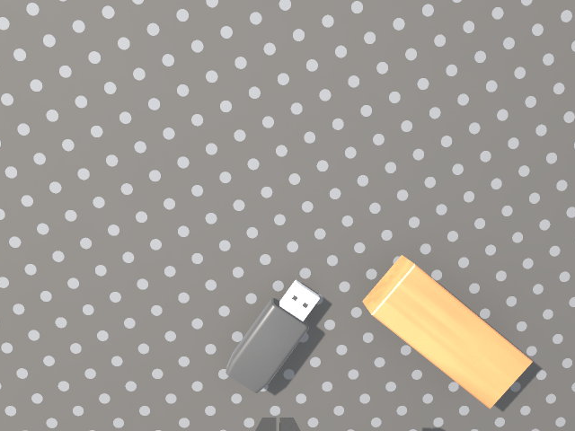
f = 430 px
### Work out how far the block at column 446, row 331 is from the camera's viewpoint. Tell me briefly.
I'd estimate 17.1 centimeters.

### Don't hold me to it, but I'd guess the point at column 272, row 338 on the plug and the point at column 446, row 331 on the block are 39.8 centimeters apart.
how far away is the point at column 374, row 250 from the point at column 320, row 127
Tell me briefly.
It comes to 5.6 centimeters.

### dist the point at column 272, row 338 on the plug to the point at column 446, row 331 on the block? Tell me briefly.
About 6.9 centimeters.

